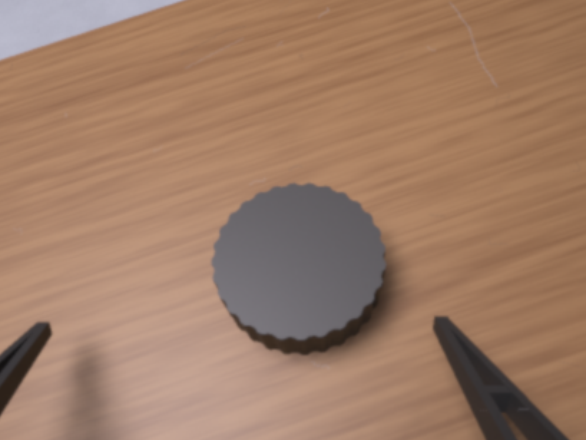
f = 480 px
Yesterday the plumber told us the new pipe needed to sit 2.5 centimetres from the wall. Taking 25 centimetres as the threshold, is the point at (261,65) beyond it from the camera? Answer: Nope
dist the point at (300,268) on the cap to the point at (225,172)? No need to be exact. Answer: 6 centimetres
